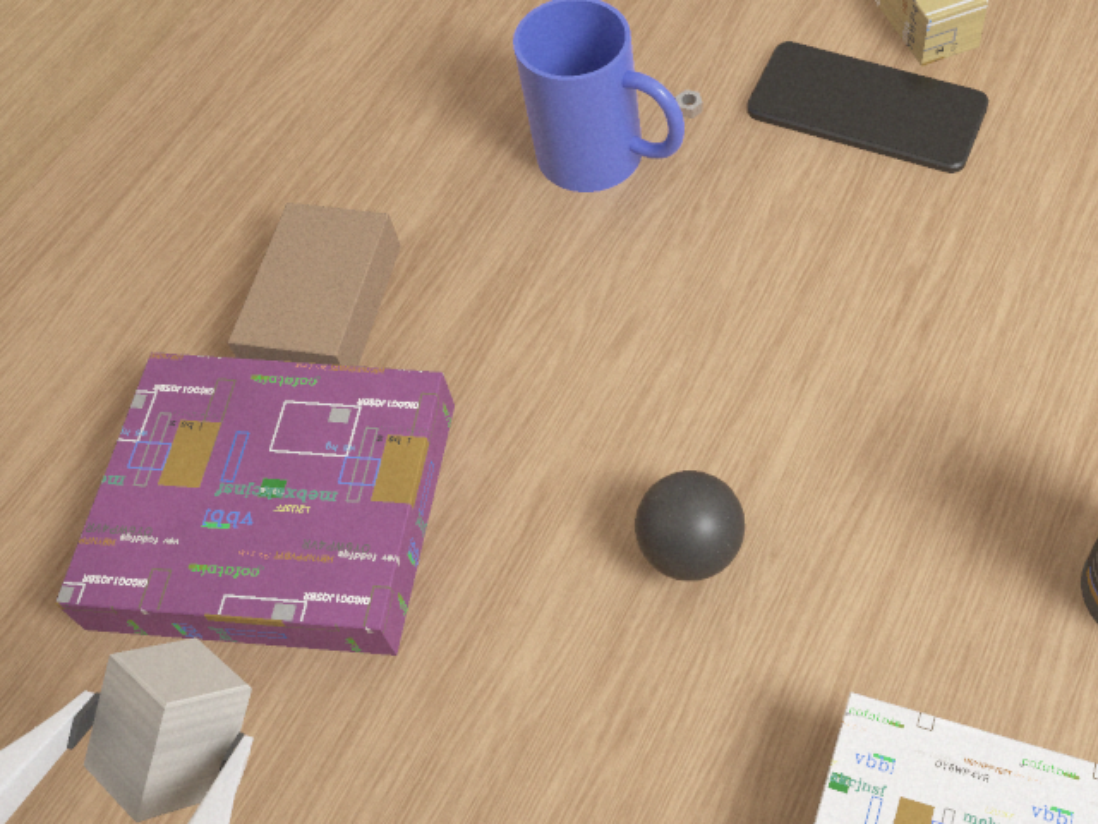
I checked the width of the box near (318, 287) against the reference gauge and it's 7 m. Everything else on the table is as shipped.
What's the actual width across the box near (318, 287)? Roughly 7 cm. The 7 m figure must have the wrong number or unit.
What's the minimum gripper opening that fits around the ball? It measures about 5.4 cm.
